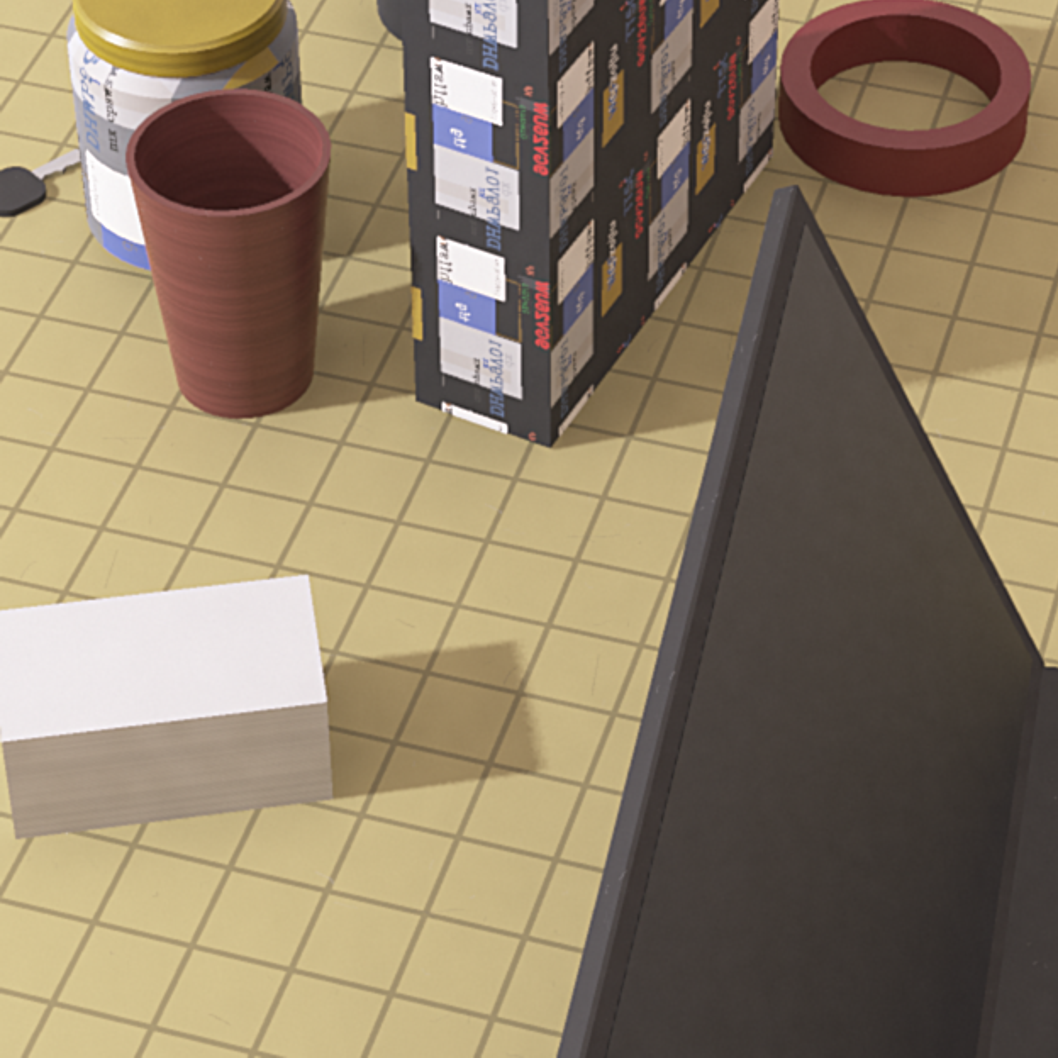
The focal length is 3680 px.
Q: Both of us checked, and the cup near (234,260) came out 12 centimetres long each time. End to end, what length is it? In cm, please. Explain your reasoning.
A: Actual size = 12.0 cm (given)
There's nothing to calculate: the length is 12.0 cm.
